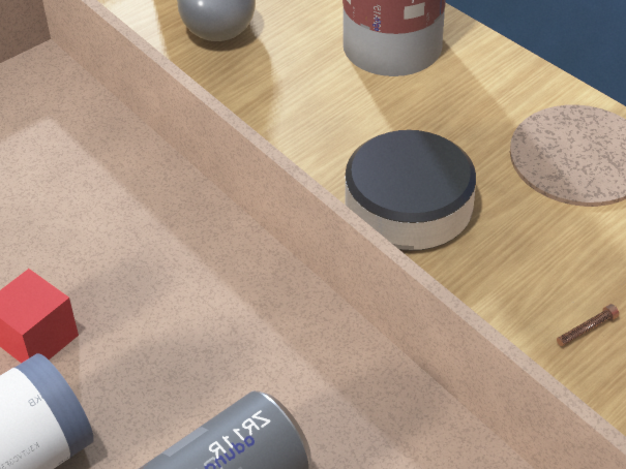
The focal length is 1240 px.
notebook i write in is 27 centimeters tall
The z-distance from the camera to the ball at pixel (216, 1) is 90.5 centimeters.
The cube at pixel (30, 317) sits 71.8 centimeters from the camera.
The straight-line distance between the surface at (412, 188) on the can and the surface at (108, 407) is 23.3 centimeters.
